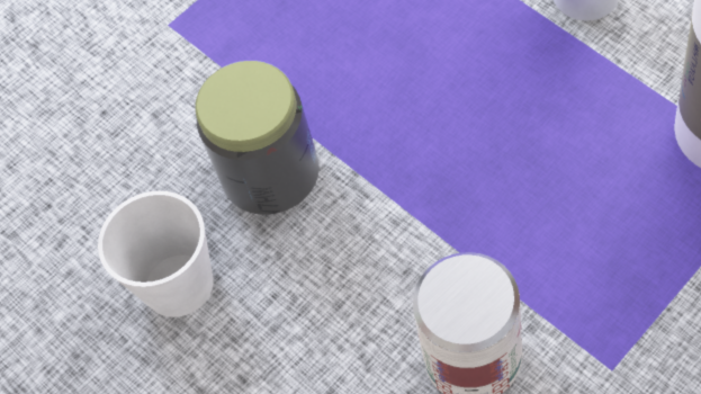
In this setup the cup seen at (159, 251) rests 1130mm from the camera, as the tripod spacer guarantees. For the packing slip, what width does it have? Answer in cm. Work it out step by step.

Depth = 113.0 cm, as given
Endpoints: (118, 206), (208, 296)
Size in the image = √((208 - 118)² + (296 - 206)²) = 127 px
Focal length ≈ 1310 px
Real size = depth × size in the image / focal length = 113.0 × 127 / 1310 = 11.0 cm
